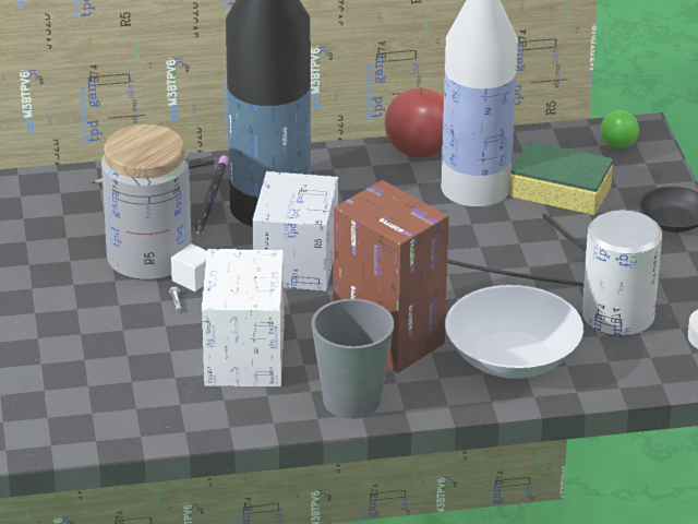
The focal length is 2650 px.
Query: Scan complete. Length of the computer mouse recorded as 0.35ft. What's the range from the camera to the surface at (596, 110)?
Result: 15ft
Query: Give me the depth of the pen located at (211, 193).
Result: 9ft
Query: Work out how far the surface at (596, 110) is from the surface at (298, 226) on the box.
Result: 7ft
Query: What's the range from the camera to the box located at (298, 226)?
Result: 9ft
